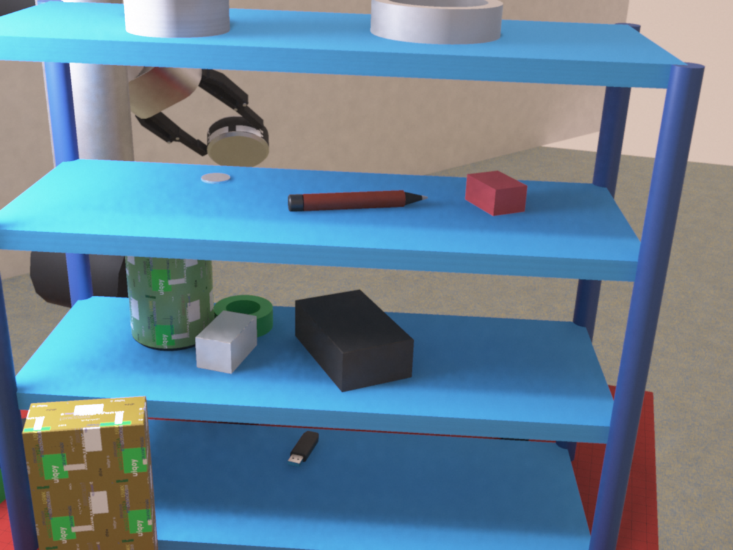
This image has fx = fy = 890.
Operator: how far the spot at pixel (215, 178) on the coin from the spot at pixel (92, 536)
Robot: Roughly 31 centimetres
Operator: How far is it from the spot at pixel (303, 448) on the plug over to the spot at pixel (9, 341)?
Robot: Roughly 30.9 centimetres
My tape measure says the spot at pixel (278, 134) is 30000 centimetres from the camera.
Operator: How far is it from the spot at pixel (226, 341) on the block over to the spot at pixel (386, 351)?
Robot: Roughly 13.4 centimetres
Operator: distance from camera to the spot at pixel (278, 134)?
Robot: 30000 centimetres can't be right. It looks like about 400.4 centimetres.
